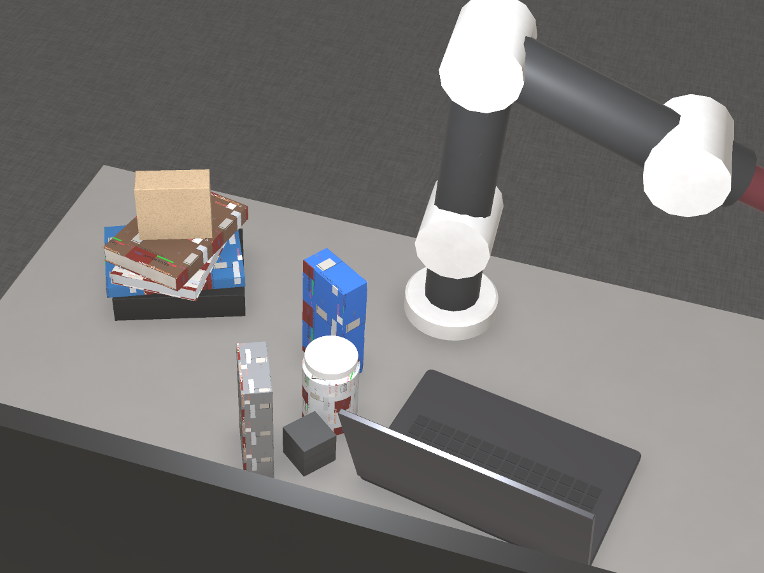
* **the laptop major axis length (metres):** 0.32
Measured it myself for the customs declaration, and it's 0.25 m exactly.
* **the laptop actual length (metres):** 0.25
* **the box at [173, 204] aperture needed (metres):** 0.08
